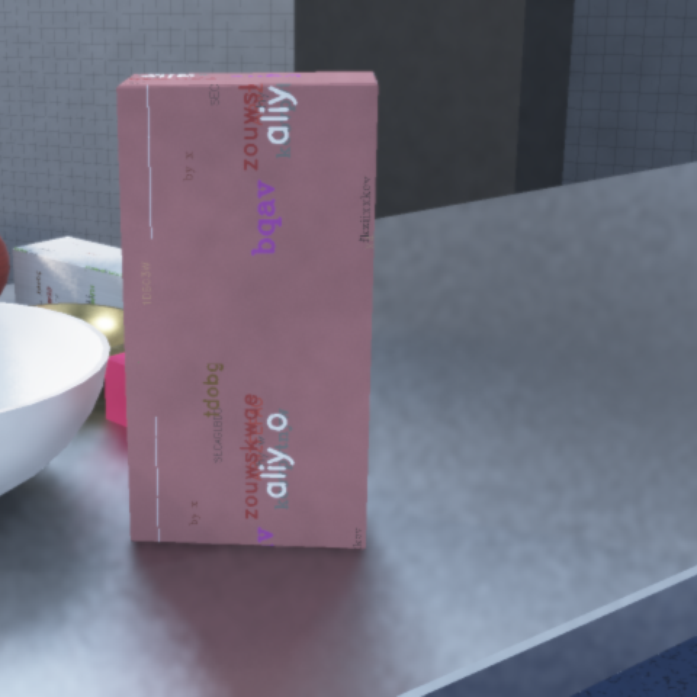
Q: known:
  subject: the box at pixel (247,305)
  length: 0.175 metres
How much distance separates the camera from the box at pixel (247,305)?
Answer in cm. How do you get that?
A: True size ≈ 17.5 cm (given)
Opposite edges: (246, 73), (246, 545)
Apparent size = 545 − 73 = 472 px
Focal length ≈ 1330 px
Distance from the camera = focal length × true size / apparent size = 1330 × 17.5 / 472 = 49.3 cm
